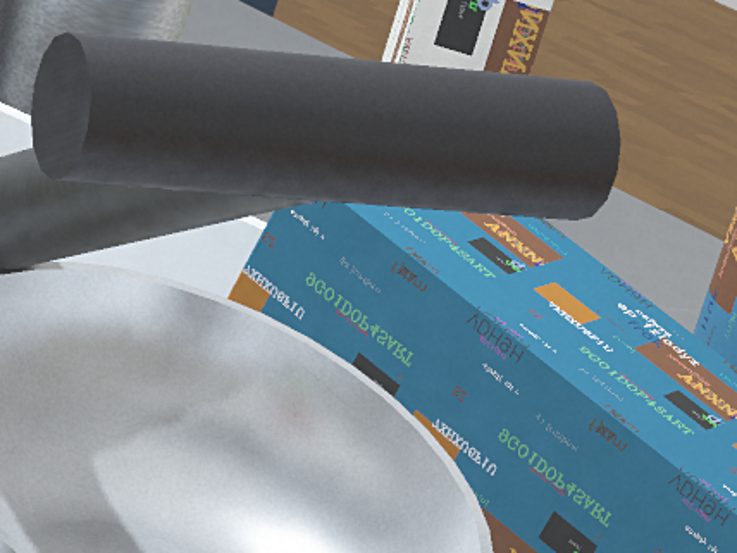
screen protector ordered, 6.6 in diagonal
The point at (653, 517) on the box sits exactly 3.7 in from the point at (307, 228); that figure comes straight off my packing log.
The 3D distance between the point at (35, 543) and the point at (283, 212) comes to 4.9 in.
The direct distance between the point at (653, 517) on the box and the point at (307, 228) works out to 3.7 in.
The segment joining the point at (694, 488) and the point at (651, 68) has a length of 146.4 in.
